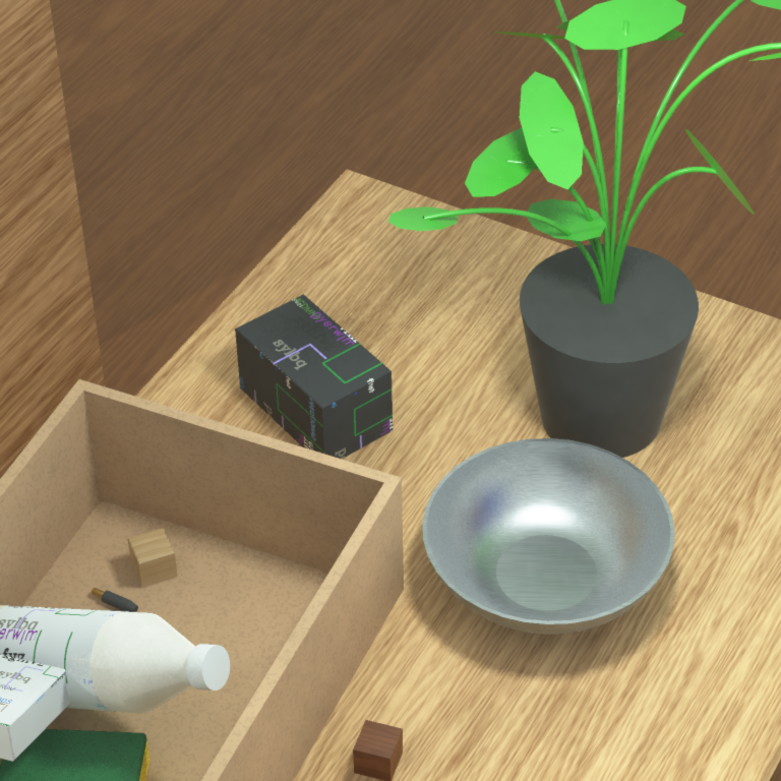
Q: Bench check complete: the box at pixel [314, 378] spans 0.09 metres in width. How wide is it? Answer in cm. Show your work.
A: Actual size = 9.0 cm (from the question)
There's nothing to calculate: the width is 9.0 cm.
